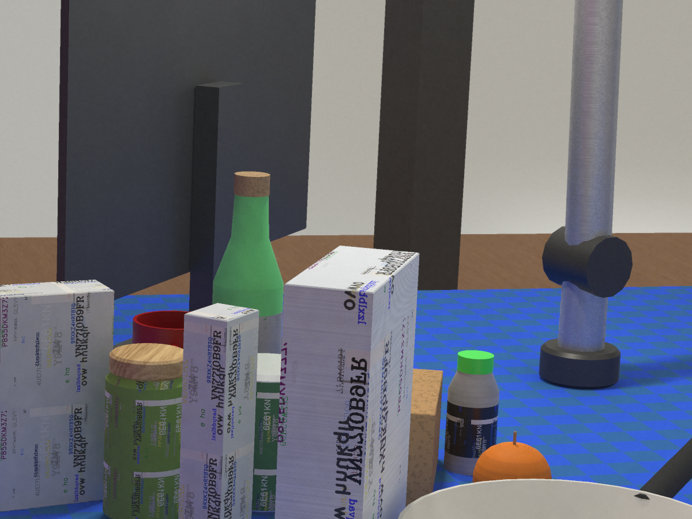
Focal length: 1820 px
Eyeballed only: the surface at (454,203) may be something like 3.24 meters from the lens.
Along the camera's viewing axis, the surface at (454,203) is 4.24 meters out.
